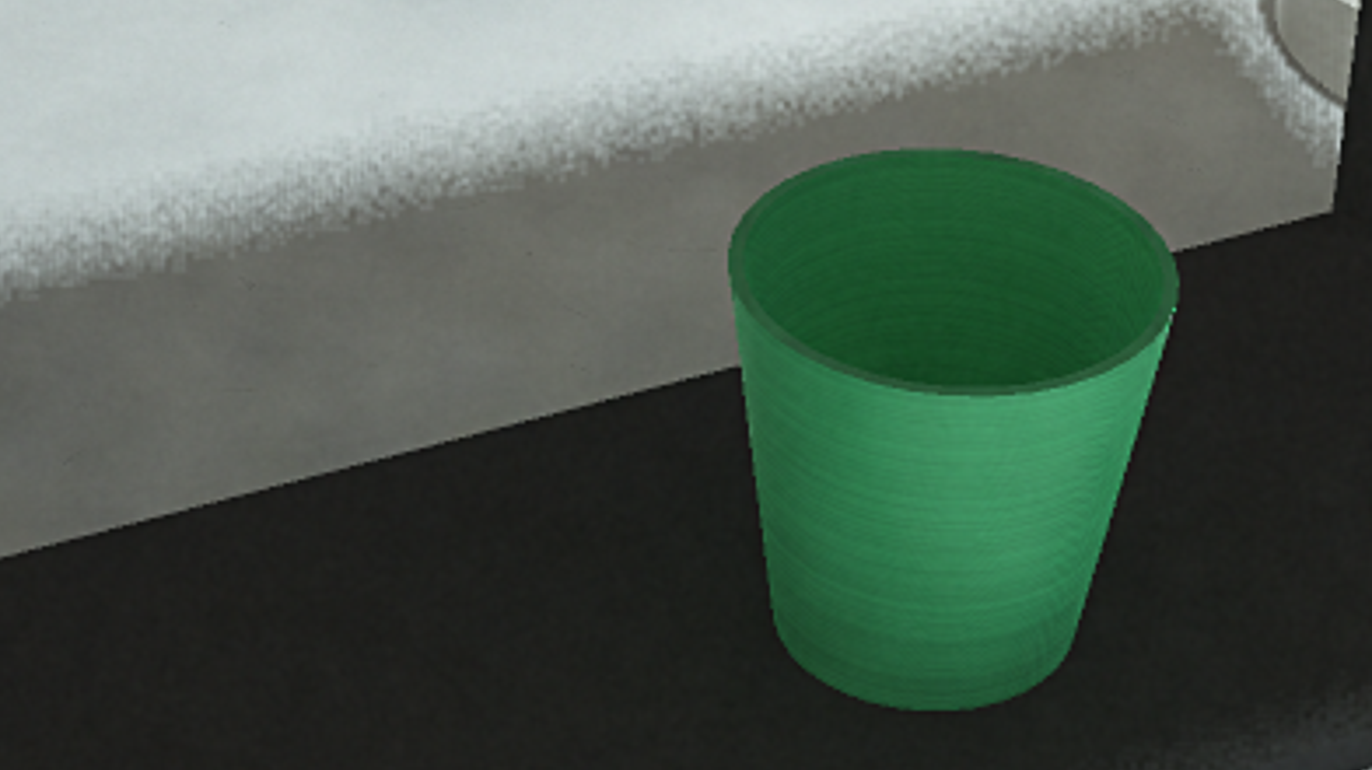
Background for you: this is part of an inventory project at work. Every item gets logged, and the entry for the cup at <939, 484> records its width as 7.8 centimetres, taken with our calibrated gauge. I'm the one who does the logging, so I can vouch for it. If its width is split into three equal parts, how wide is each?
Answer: Going by the figure you gave, it's 2.6 centimetres.
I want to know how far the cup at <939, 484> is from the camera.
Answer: It's 79 centimetres away.
